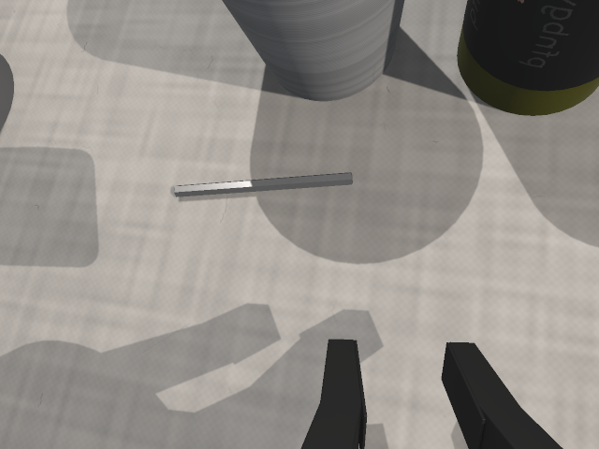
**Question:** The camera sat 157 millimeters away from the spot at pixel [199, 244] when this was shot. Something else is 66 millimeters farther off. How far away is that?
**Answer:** That would be 223 millimeters.

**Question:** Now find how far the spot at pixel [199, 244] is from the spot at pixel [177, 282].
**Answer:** The segment joining the spot at pixel [177, 282] and the spot at pixel [199, 244] has a length of 16 millimeters.

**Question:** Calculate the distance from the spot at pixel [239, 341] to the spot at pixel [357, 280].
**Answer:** A string stretched from the spot at pixel [239, 341] to the spot at pixel [357, 280] would measure 44 millimeters.

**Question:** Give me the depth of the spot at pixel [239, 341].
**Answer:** The depth of the spot at pixel [239, 341] is 144 millimeters.

